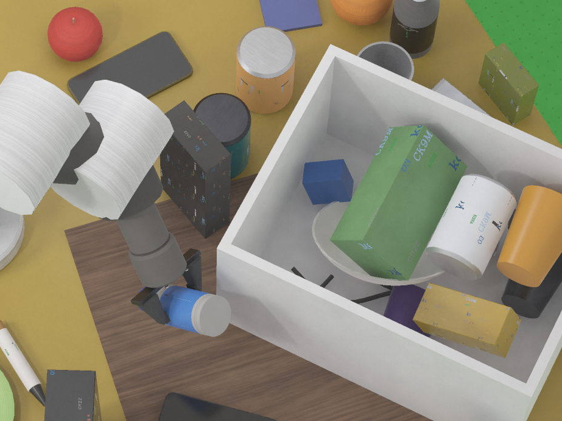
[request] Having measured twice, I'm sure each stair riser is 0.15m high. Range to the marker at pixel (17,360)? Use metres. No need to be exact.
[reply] 2.9m or so.
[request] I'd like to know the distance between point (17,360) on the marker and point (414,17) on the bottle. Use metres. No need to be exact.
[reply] Close to 0.7m.
